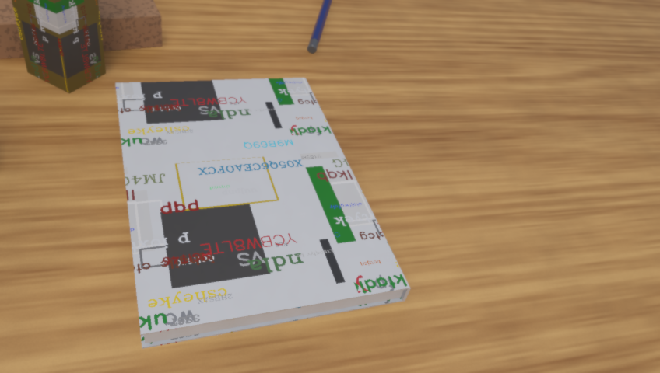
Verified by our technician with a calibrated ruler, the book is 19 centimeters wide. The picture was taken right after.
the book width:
19 centimeters.
